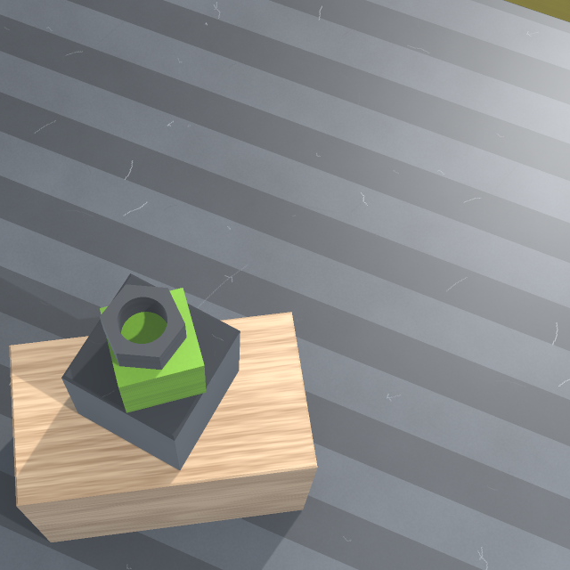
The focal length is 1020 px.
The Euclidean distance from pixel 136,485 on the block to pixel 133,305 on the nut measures 75 millimetres.
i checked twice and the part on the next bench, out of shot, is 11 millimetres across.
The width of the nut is 19 millimetres.
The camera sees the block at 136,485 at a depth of 316 millimetres.
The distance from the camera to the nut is 268 millimetres.
